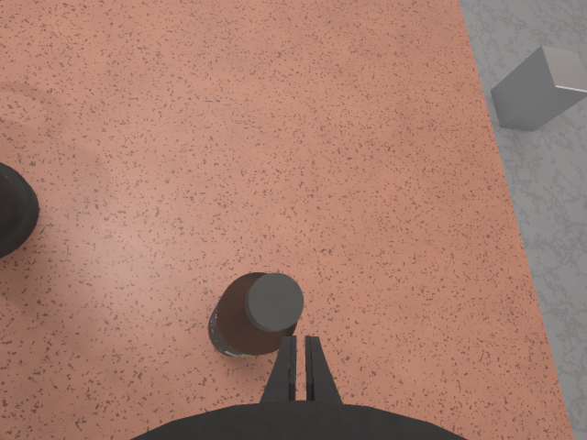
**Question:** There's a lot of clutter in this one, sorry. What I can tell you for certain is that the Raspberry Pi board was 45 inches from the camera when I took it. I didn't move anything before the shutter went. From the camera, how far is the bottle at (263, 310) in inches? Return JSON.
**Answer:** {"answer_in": 7.8}

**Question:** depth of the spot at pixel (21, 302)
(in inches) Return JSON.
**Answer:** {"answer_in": 12.4}

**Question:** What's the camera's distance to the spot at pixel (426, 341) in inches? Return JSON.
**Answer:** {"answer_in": 15.6}

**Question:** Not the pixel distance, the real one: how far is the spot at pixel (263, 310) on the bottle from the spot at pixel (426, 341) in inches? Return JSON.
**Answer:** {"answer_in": 10.4}

